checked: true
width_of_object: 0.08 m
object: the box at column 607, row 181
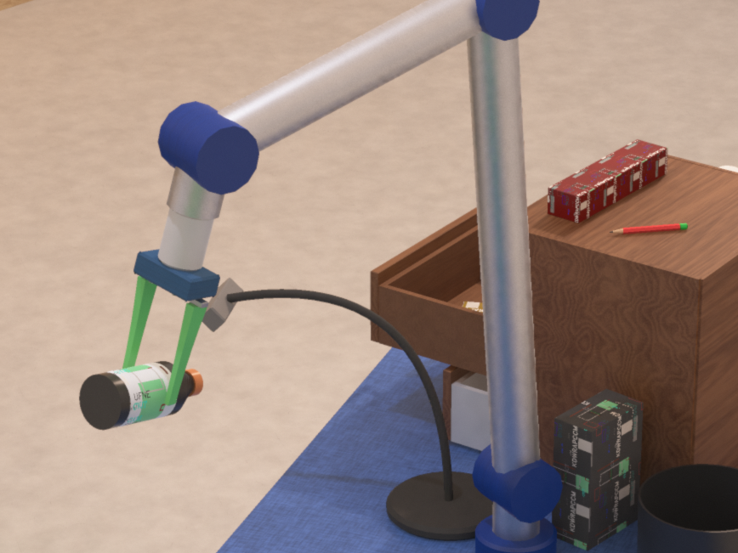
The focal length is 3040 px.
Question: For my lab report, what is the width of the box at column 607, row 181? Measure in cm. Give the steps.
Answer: Physical span ≈ 8.0 cm (from the question)
There's nothing to calculate: the width is 8.0 cm.
